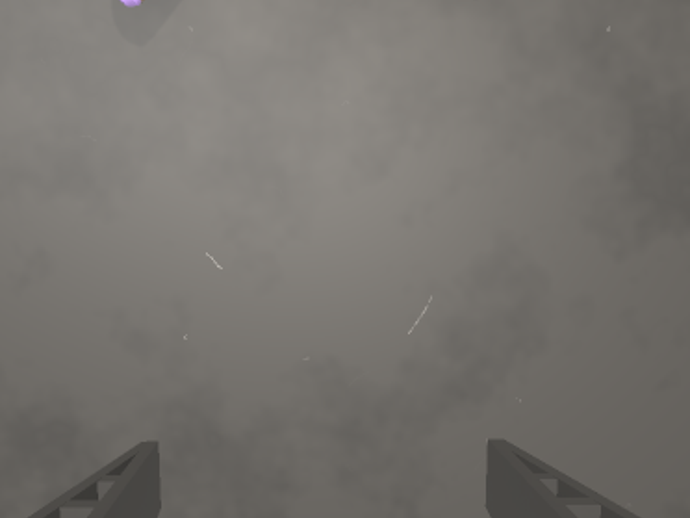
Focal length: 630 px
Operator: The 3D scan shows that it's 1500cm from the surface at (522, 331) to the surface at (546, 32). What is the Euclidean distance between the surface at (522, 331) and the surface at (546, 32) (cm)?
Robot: It looks closer to 12.2cm, so I'd double-check that 1500cm.
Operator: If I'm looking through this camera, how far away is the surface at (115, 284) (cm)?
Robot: 26.1cm
